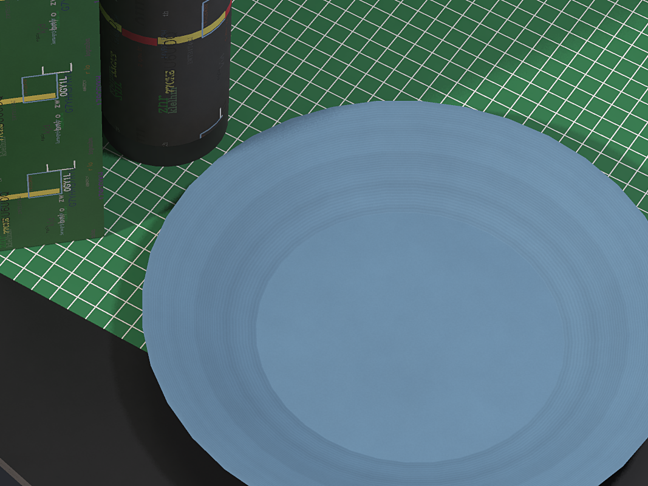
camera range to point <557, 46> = 1.42 m
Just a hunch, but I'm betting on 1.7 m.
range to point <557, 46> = 1.42 m
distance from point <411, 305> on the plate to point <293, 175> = 0.09 m
